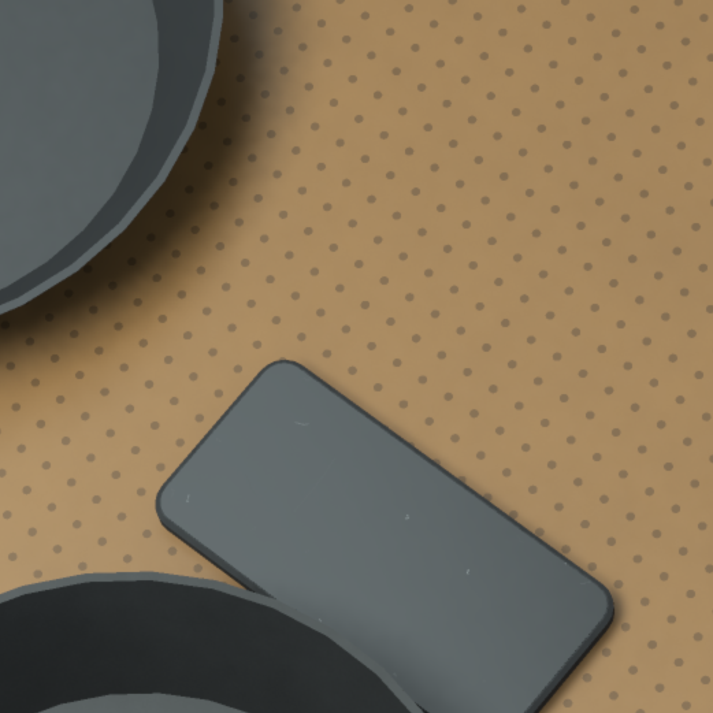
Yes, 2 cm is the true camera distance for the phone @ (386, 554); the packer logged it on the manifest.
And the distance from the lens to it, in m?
2 cm can't be right. It looks like about 2 m.
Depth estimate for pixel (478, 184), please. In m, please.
Maybe 2.05 m.
